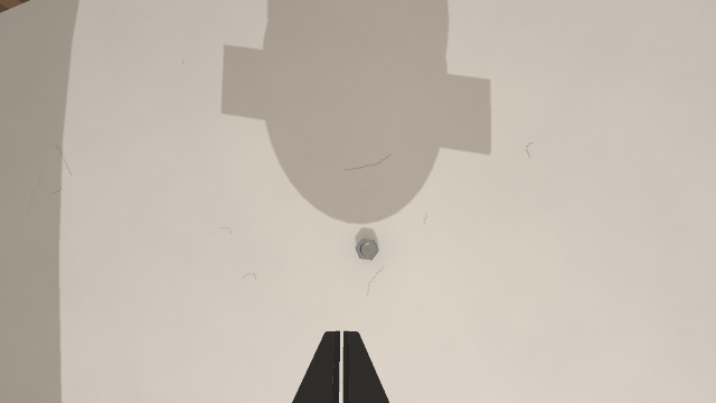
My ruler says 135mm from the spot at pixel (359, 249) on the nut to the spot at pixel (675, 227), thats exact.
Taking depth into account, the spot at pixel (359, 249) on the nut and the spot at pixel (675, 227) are 135mm apart.
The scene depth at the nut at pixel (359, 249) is 167mm.
